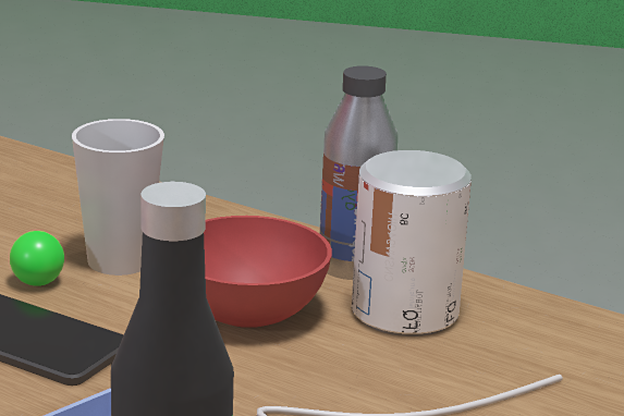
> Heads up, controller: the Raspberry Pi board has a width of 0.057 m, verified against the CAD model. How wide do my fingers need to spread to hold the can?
About 0.072 m.
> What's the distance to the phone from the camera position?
About 1.105 m.
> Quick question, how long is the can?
About 0.126 m.
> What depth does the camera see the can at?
About 1.084 m.
